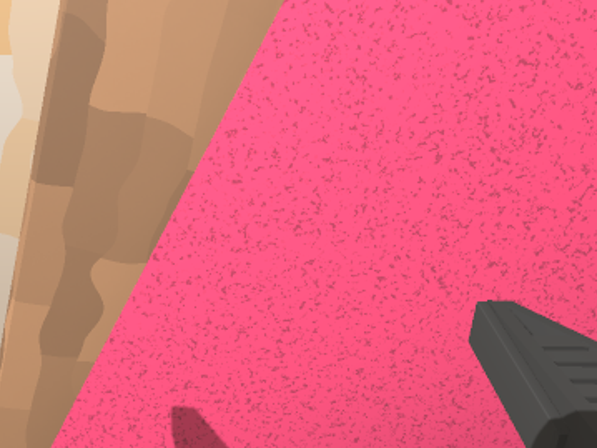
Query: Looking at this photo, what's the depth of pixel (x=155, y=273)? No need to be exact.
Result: 17 cm
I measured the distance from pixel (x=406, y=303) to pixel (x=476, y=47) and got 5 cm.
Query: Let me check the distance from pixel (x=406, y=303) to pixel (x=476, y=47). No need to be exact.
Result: 5 cm
